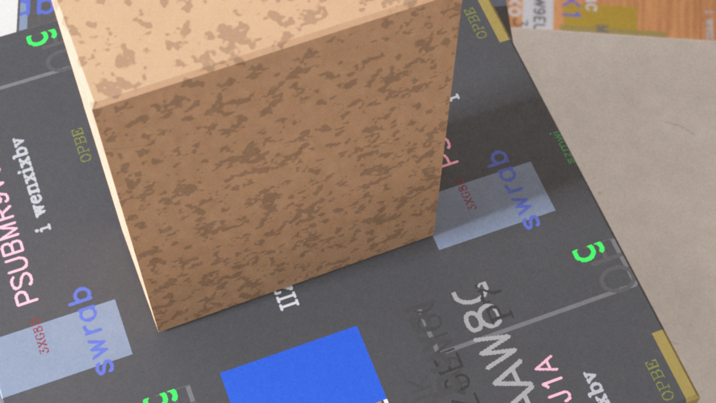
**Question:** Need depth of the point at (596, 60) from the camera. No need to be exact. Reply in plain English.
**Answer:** The depth is 43 cm.

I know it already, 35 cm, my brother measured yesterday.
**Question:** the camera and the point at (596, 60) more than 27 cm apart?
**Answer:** yes

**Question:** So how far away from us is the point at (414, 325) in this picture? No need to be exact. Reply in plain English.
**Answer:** 26 cm.

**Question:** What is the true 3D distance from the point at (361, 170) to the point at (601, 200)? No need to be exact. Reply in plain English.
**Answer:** It comes to 11 cm.

